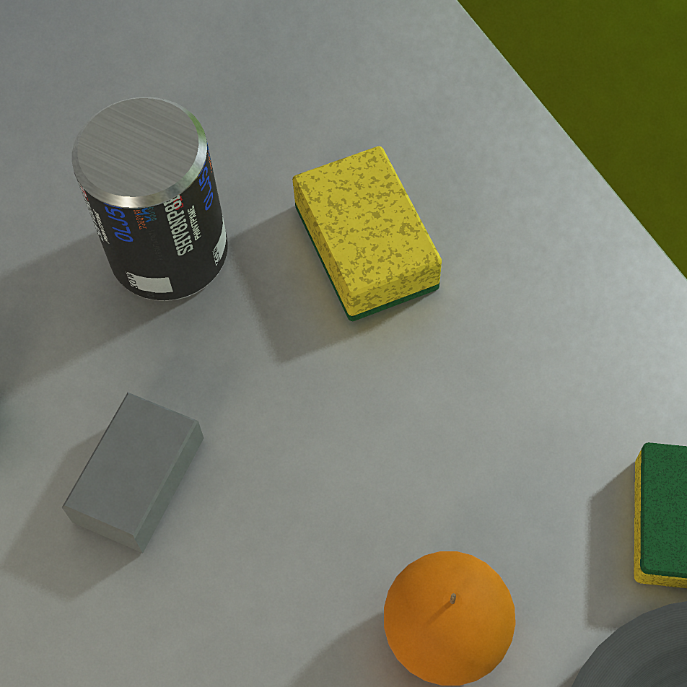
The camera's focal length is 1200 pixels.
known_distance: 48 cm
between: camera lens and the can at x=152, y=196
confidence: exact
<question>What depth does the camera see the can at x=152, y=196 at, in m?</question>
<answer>0.48 meters</answer>
